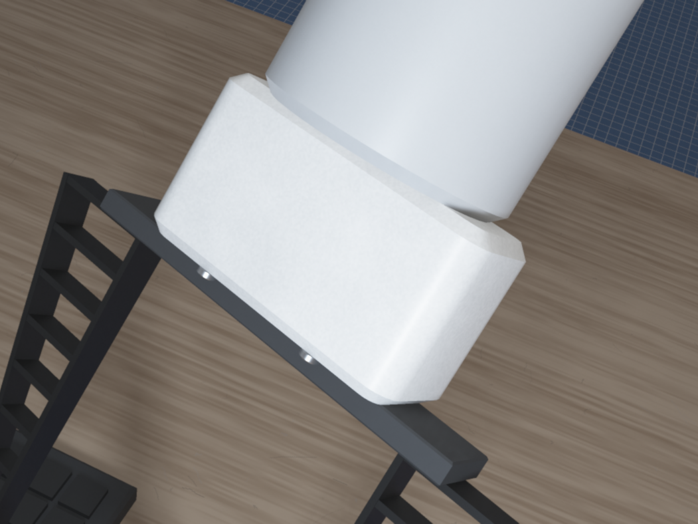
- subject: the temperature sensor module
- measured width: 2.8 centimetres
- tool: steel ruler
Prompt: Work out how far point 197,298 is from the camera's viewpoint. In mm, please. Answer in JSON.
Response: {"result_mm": 604}

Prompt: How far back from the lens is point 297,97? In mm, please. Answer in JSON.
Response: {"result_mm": 223}

